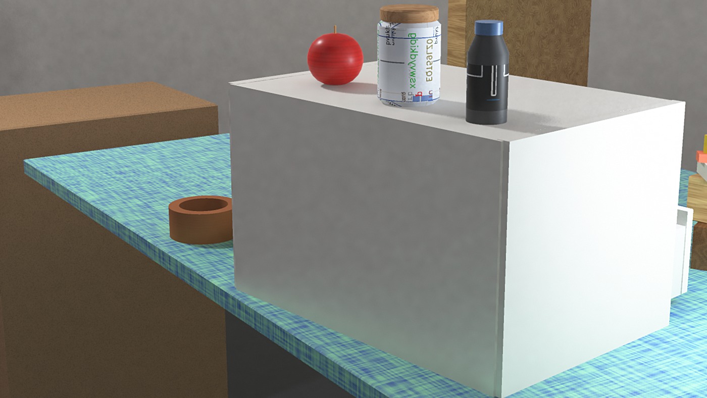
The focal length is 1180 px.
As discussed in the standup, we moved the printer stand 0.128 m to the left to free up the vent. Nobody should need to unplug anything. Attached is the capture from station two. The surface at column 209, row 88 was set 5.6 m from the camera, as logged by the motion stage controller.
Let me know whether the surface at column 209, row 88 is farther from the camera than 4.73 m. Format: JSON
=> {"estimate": true}
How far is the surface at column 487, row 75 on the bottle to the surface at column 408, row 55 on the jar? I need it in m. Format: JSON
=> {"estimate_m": 0.13}
